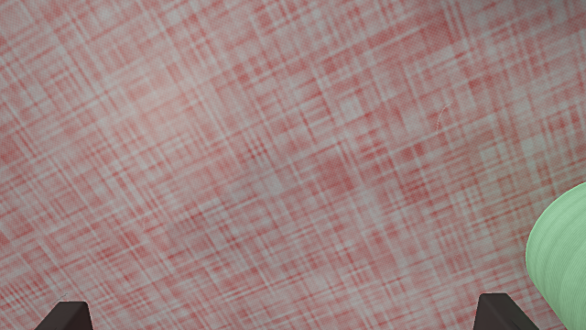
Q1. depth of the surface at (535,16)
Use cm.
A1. 9.4

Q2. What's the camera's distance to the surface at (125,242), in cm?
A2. 11.8

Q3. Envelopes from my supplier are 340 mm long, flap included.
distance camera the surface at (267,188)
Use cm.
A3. 11.1

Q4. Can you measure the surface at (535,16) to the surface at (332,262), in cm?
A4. 9.1

